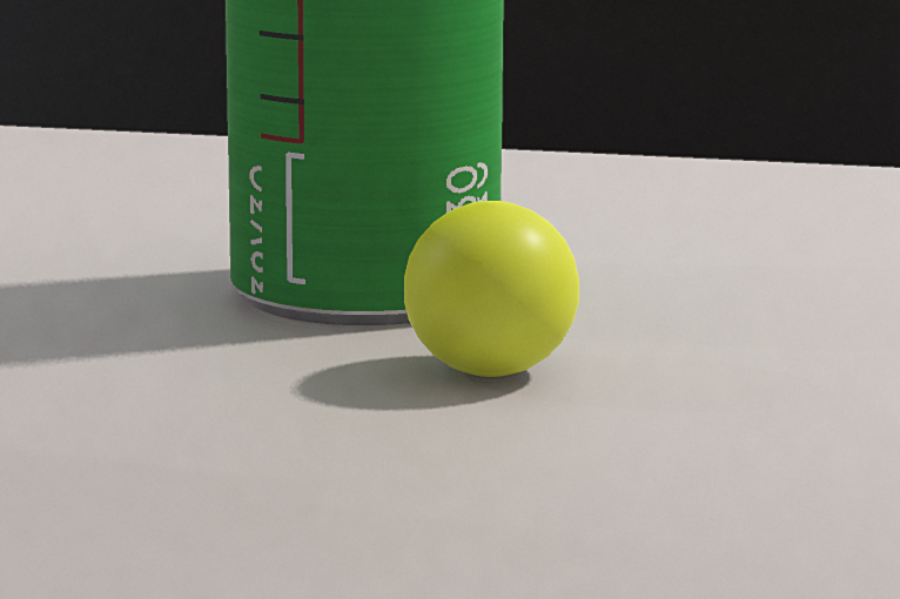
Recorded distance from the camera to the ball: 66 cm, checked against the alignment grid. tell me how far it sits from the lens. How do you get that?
Depth ≈ 66.0 cm (your figure)
So the depth is 66.0 cm.
